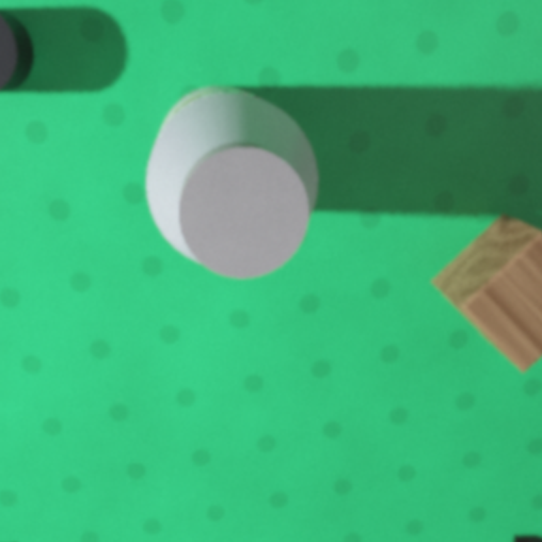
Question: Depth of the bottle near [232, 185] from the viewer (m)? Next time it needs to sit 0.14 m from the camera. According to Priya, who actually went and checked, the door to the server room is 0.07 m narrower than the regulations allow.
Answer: 0.176 m, roughly.

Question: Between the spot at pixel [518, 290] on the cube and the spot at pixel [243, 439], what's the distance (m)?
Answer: Looks like 0.141 m.

